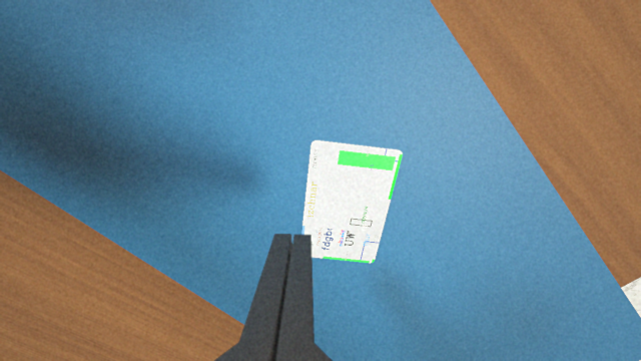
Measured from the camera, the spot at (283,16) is 126 mm away.
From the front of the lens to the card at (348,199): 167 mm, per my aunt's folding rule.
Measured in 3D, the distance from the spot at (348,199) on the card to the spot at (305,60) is 84 mm.
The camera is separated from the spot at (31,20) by 128 mm.
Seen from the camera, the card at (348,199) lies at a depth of 167 mm.
